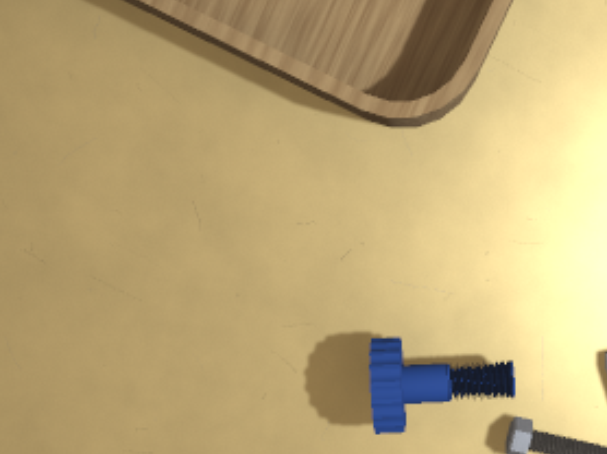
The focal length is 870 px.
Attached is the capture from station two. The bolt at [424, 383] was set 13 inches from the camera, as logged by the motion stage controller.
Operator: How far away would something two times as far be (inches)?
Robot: 26 inches
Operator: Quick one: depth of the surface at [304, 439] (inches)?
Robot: ~14.3 inches
